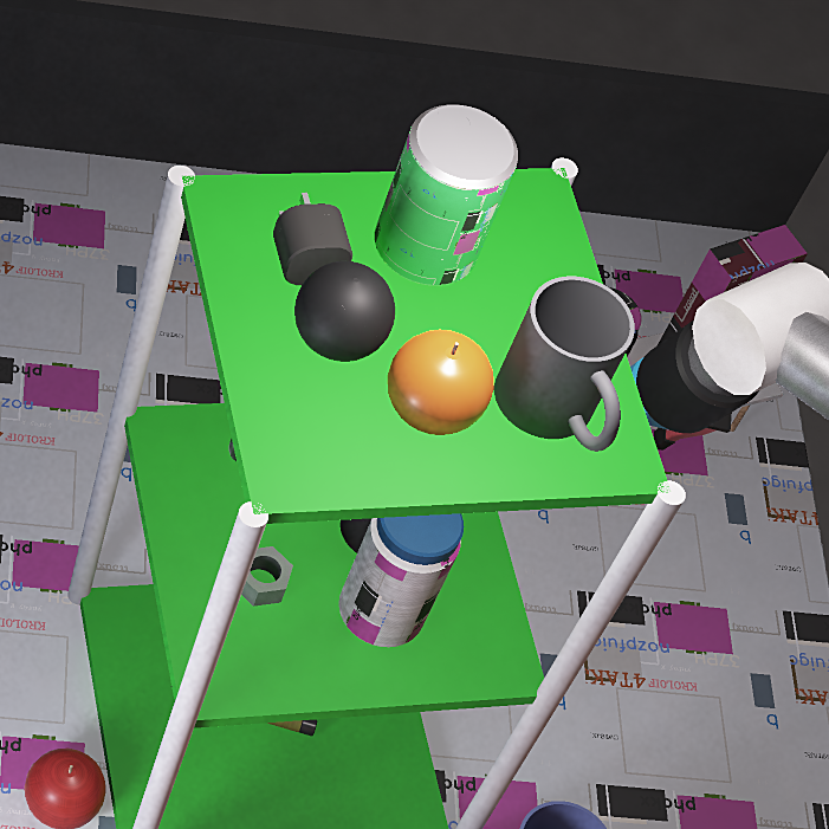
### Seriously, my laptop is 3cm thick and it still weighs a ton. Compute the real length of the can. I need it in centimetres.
13cm

